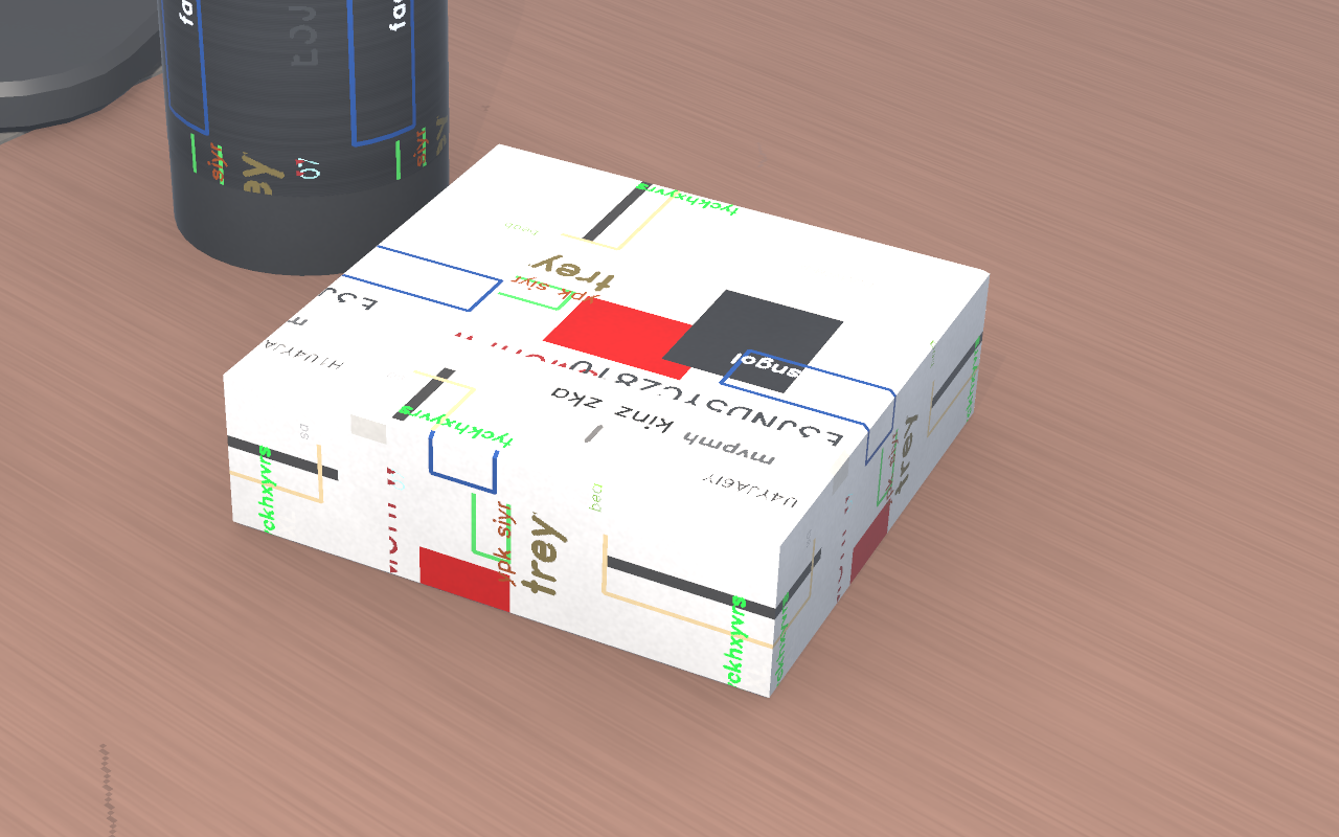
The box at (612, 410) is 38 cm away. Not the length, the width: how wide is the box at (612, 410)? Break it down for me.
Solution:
Distance from the camera ≈ 38.0 cm (from the question)
Edges: (314, 299), (912, 496)
Size in pixels = √((912 - 314)² + (496 - 299)²) = 630 px
Focal length ≈ 2640 px
Physical size = distance from the camera × size in pixels / focal length = 38.0 × 630 / 2640 = 9.1 cm
